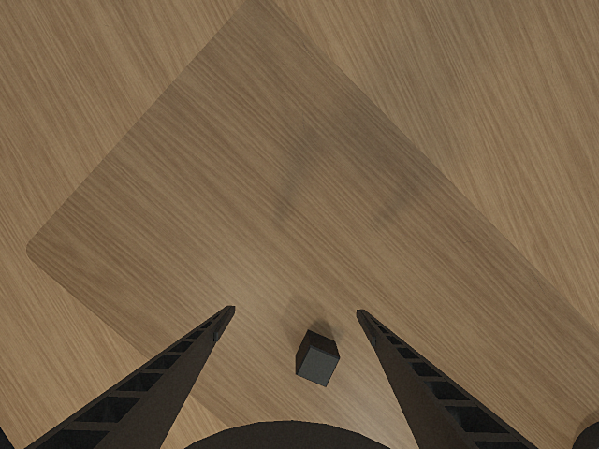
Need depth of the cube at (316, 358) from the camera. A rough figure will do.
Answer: Around 24 centimeters.
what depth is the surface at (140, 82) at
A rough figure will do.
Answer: Around 25 centimeters.
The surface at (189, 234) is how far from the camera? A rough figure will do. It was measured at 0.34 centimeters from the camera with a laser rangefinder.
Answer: I think there's been a mix-up: it looks like 26 centimeters, not 0.34 centimeters.
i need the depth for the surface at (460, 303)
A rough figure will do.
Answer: Around 28 centimeters.
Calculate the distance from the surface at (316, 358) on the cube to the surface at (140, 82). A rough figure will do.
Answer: Around 33 centimeters.
